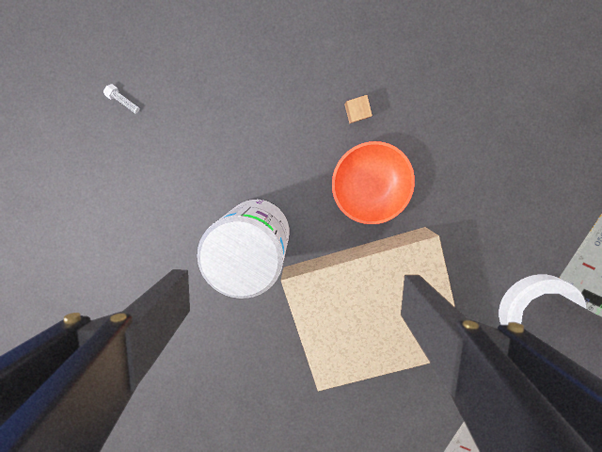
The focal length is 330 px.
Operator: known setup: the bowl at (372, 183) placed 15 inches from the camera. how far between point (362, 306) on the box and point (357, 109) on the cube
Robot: 8.3 inches.
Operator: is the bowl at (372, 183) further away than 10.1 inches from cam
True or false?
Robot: True.
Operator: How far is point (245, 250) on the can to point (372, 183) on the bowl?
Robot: 6.9 inches.
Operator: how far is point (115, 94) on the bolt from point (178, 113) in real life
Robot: 2.6 inches.
